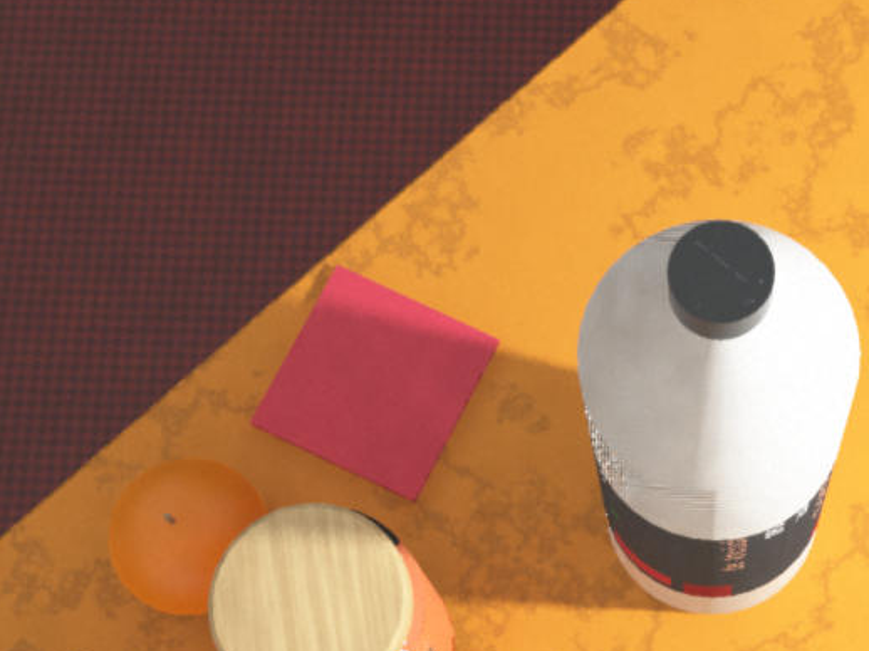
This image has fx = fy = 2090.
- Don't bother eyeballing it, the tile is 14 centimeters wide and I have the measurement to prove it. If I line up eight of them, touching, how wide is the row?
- 112 centimeters
